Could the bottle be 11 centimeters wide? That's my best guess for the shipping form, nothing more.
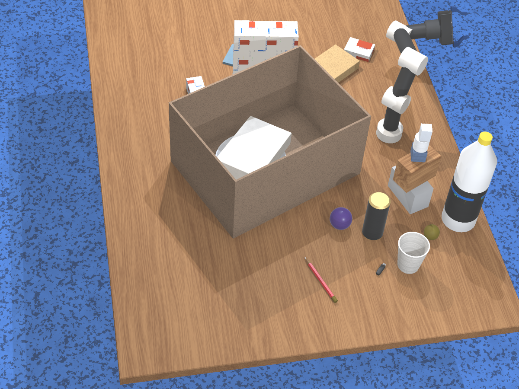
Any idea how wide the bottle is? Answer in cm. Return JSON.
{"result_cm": 9}
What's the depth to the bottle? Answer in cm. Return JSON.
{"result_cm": 235}
